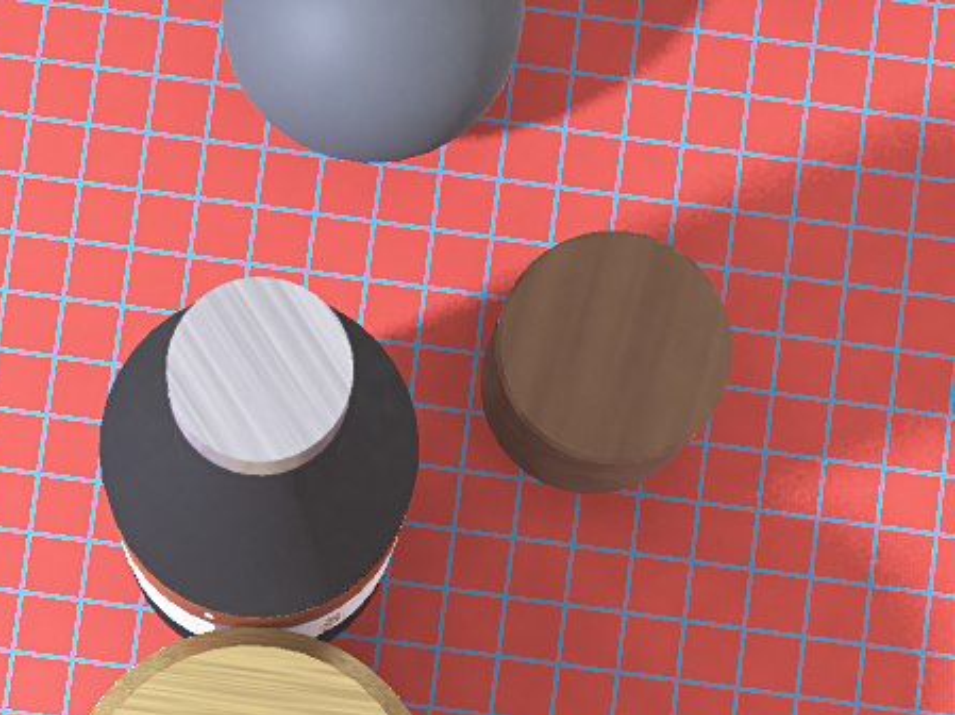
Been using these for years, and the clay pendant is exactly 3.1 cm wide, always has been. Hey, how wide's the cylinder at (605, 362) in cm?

About 4.9 cm.

